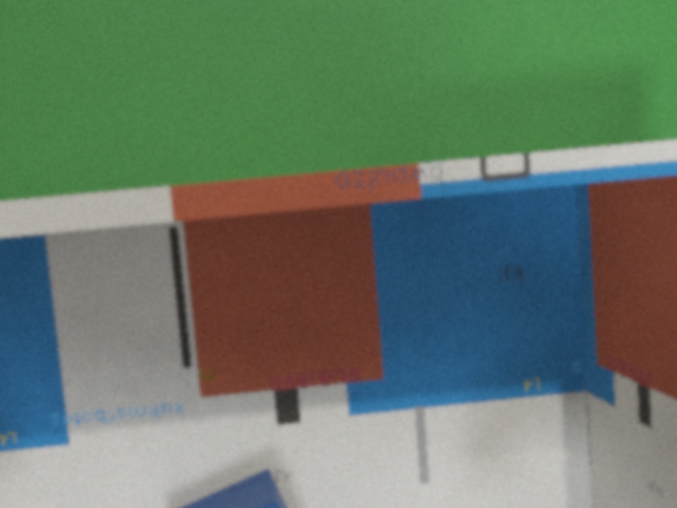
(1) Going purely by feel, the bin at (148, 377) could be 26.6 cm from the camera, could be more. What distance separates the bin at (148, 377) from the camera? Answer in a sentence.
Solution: It's about 24.3 cm away.
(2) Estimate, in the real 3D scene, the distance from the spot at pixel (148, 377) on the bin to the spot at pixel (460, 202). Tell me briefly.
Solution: Somewhere around 9.4 cm.
